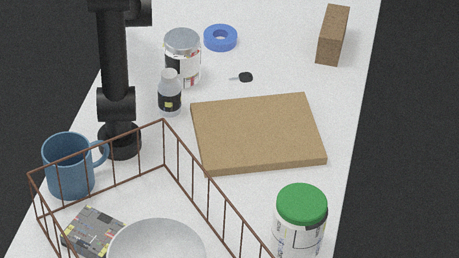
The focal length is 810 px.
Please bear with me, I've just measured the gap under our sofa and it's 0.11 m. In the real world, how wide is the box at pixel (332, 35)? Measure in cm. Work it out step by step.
Depth ~ 159.4 cm
Opposite edges: (320, 32), (343, 37)
Span in the image = sqrt((343 - 320)**2 + (37 - 32)**2) = 24 px
Real span = depth * span in the image / focal length = 159.4 * 24 / 810 = 4.7 cm
